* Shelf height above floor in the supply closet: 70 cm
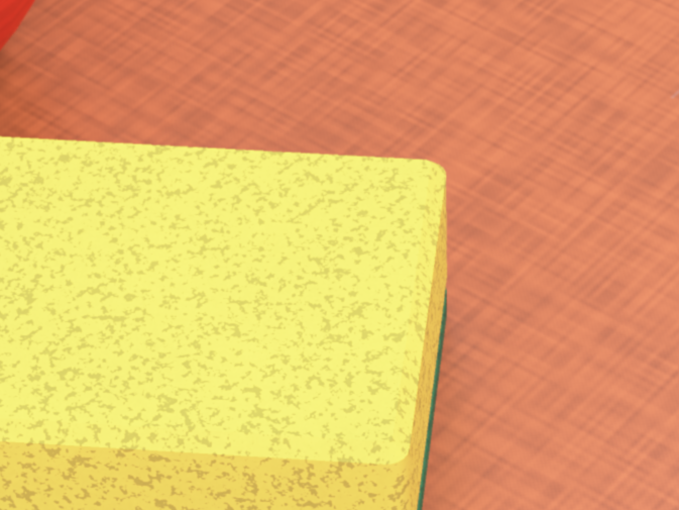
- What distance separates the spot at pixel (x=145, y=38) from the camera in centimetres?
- 51.4 cm
